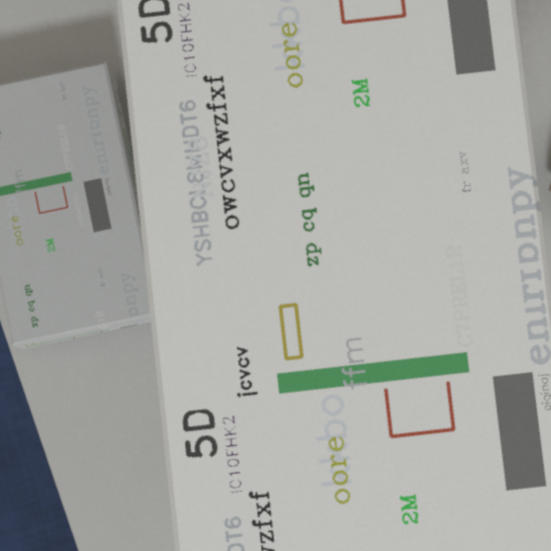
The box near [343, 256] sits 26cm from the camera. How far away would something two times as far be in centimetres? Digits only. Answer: 52
